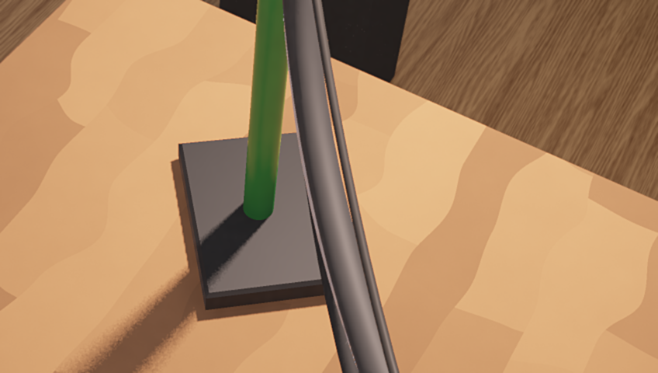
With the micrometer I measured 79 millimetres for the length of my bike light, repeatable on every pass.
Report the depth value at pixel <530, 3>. 2190 millimetres.
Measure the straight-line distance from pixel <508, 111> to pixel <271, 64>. 1500 millimetres.
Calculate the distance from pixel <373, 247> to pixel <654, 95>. 1528 millimetres.
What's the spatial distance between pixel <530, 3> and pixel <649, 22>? 225 millimetres.
